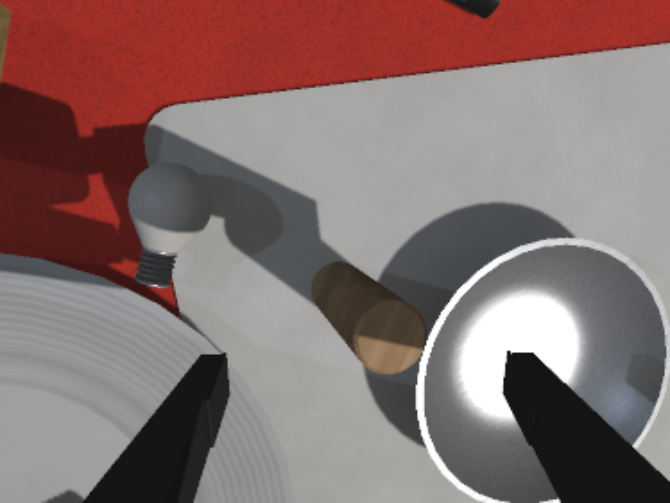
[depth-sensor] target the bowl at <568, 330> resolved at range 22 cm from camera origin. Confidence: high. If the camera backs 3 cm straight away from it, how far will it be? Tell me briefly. That would be 25 cm.
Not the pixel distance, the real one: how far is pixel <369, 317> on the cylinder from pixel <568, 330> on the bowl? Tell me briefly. It comes to 11.9 cm.
